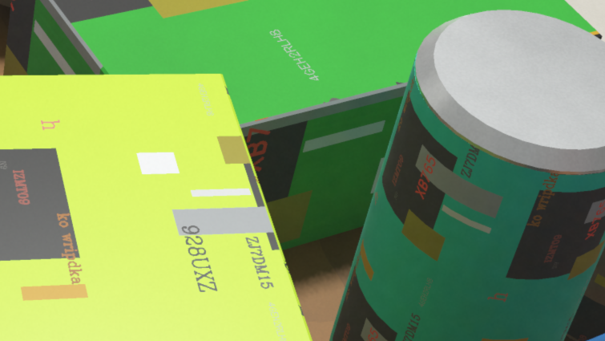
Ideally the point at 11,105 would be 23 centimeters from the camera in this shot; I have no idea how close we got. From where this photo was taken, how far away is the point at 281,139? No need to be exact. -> about 53 centimeters
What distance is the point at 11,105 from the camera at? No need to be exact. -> about 37 centimeters
